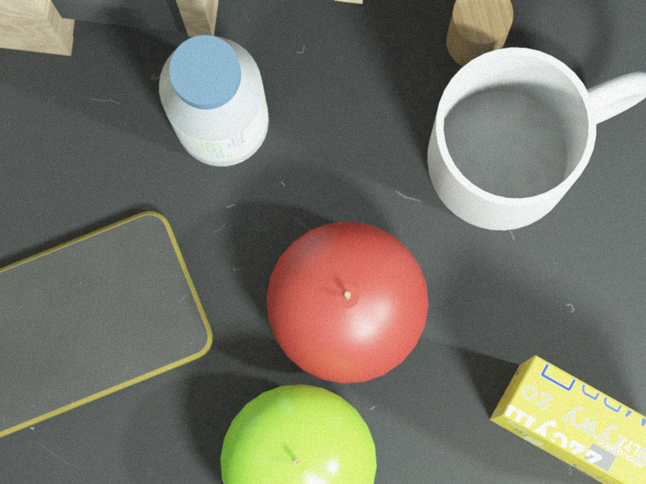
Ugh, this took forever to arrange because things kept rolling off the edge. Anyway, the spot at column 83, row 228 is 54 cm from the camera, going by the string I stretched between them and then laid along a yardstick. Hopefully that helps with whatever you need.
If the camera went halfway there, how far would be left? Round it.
27 cm
